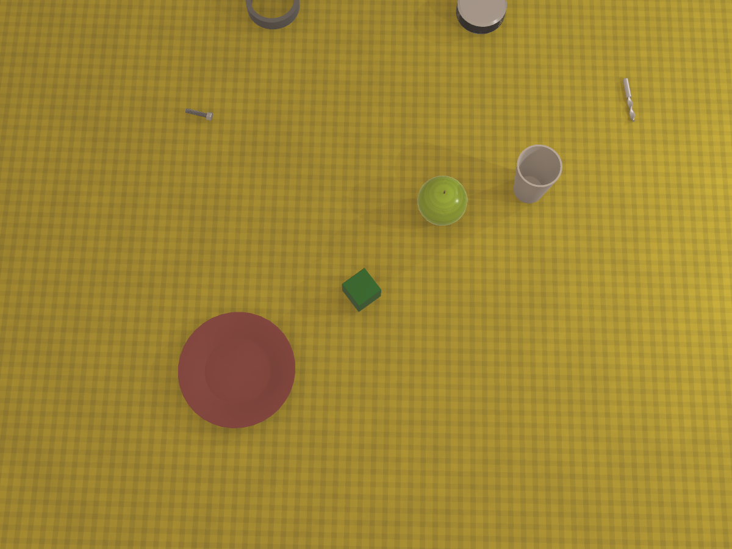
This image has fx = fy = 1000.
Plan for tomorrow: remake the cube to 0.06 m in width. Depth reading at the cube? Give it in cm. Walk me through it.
Physical size ≈ 4.8 cm
Opposite edges: (349, 299), (373, 280)
Size in pixels = sqrt((373 - 349)^2 + (299 - 280)^2) = 31 px
Distance from the camera = focal length * physical size / size in pixels = 1000 * 4.8 / 31 = 154.8 cm
